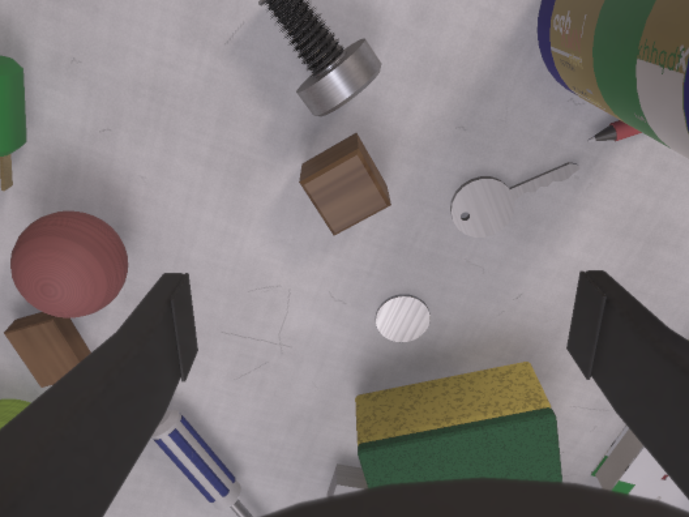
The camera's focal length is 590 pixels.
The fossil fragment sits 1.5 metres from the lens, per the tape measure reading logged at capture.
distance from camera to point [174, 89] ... 0.228 metres
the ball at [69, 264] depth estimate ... 0.218 metres
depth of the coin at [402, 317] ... 0.274 metres
